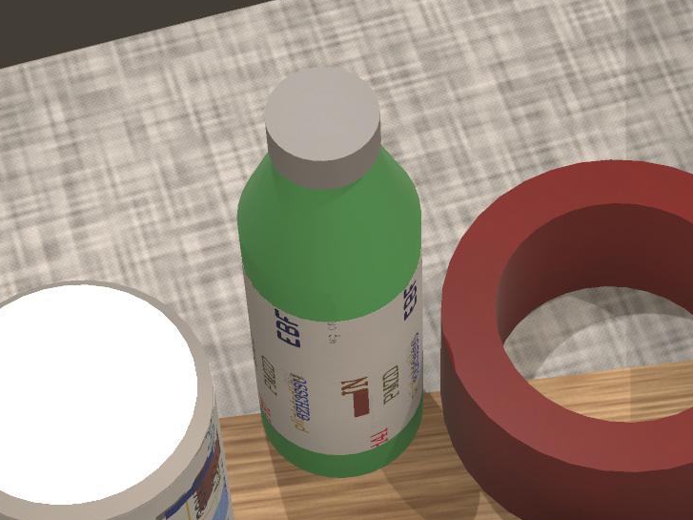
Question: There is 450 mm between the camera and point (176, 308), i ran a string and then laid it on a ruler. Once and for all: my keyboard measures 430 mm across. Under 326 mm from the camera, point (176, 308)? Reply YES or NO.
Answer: NO

